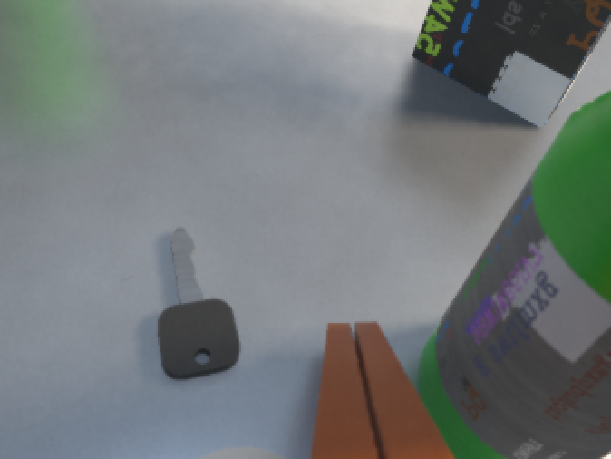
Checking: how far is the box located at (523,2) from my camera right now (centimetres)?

Approx. 21.2 centimetres.

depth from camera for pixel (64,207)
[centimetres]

Approx. 17.4 centimetres.

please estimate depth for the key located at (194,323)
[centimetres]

Approx. 15.5 centimetres.

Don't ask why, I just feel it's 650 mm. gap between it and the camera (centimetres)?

Approx. 15.5 centimetres.

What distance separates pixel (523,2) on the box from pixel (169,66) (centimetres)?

Approx. 14.4 centimetres.

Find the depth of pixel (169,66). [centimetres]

Approx. 22.4 centimetres.

